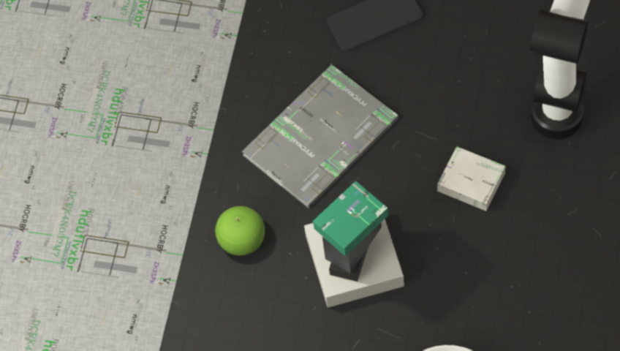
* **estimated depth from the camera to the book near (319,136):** 2.9 m
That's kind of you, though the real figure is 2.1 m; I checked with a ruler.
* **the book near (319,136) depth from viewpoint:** 2.1 m
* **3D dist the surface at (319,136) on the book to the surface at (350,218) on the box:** 0.2 m
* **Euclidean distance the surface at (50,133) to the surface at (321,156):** 0.7 m
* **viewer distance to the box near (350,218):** 1.9 m
